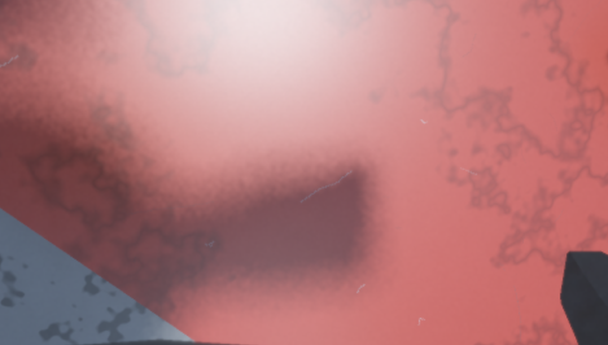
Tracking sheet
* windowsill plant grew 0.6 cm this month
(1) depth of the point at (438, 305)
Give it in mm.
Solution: Approx. 175mm.
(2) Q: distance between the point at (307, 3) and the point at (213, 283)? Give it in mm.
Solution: Approx. 67mm.
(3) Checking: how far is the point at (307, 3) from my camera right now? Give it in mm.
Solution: Approx. 145mm.
